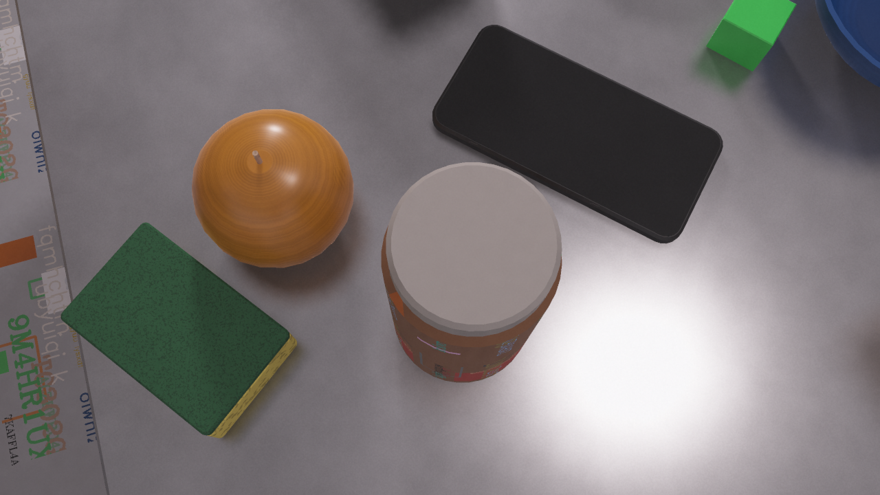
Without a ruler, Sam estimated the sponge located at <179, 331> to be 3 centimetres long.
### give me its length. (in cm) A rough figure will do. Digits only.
10

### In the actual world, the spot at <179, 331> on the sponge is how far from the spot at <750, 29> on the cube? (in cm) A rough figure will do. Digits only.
33

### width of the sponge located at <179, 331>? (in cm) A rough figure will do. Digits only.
6

